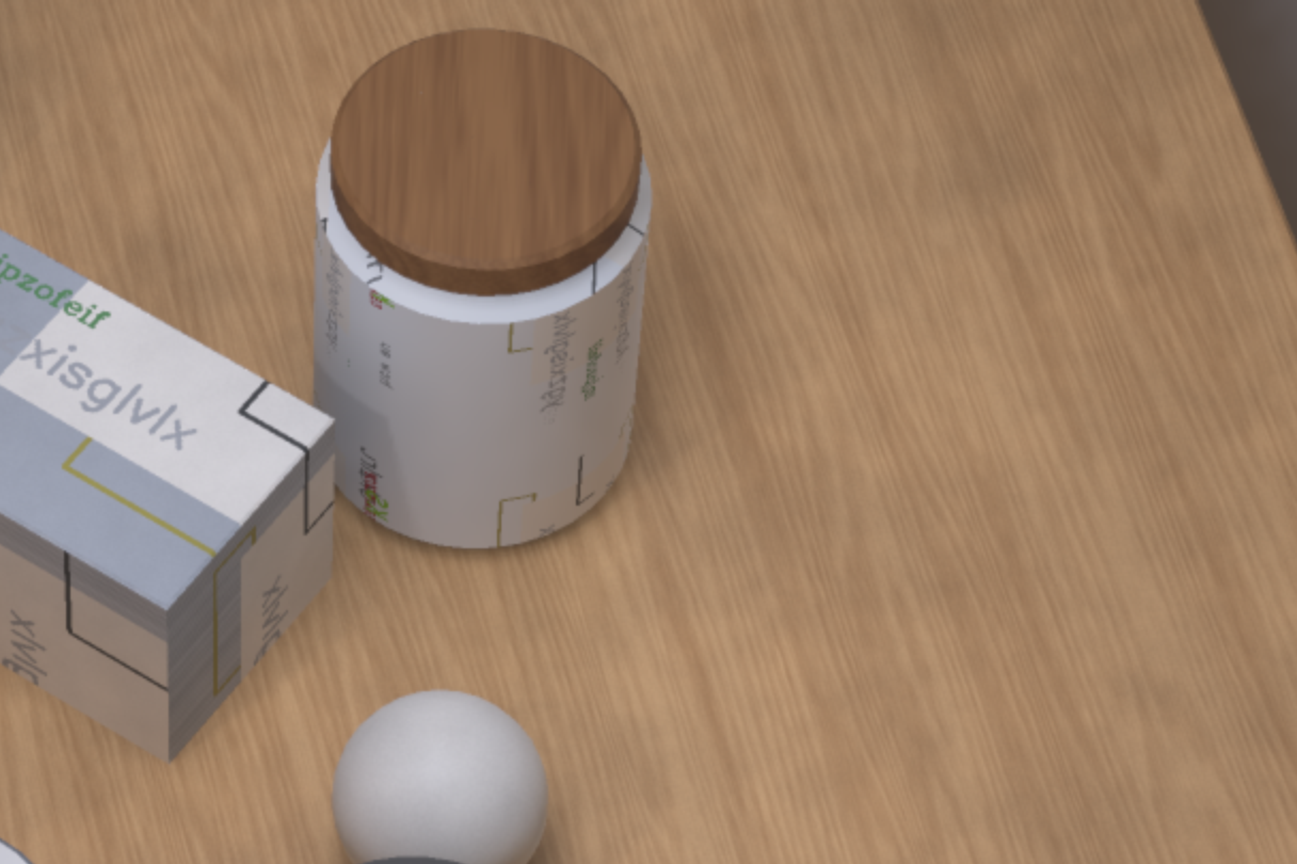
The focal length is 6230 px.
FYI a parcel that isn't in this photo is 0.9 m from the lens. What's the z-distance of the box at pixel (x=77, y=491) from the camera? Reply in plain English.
1.6 m or so.
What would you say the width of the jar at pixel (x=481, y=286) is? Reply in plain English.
My estimate is 0.1 m.
